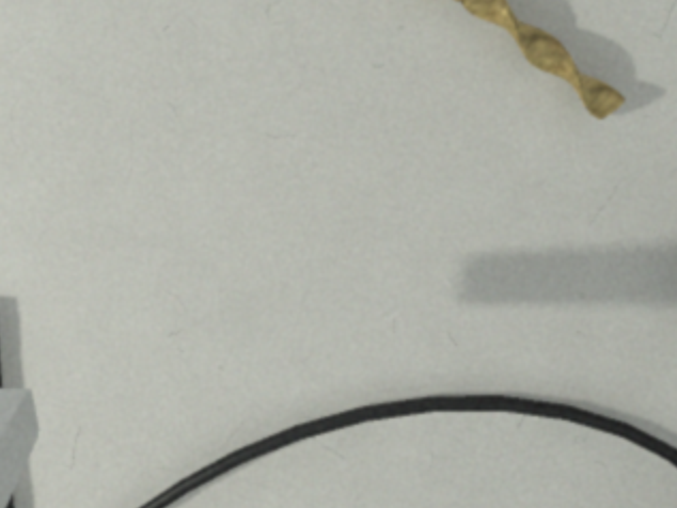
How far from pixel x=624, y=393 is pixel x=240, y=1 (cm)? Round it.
roughly 11 cm
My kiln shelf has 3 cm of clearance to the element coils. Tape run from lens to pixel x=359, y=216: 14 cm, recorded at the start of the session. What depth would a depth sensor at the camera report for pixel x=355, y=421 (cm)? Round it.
roughly 15 cm
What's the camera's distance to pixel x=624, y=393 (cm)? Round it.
roughly 16 cm
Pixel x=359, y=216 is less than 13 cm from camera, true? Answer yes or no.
no
